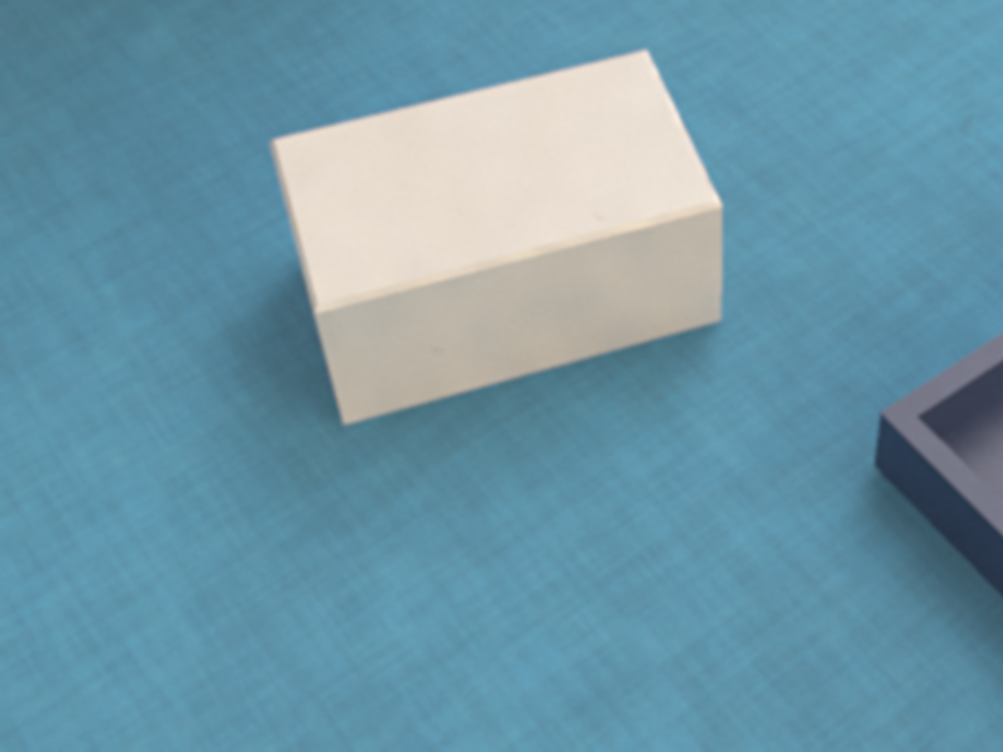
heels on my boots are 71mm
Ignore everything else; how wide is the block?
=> Roughly 61mm
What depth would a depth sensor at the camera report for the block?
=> Roughly 258mm
